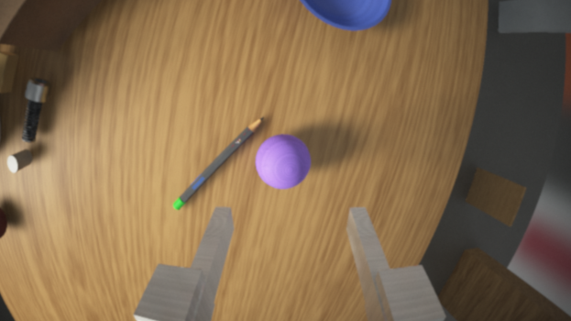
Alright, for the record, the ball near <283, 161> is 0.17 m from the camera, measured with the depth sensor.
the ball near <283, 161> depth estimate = 0.17 m.
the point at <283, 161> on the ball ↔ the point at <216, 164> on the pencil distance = 0.058 m.
